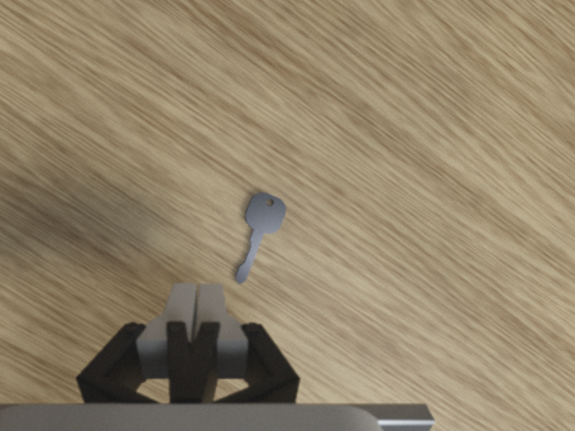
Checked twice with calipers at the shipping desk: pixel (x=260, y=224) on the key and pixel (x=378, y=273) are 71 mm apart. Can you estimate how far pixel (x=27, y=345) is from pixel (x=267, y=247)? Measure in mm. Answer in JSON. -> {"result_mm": 134}
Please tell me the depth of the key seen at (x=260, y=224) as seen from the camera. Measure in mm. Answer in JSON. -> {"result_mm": 178}
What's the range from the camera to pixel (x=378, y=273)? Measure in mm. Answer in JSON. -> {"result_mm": 198}
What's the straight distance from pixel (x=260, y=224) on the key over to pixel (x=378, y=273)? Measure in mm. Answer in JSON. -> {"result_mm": 71}
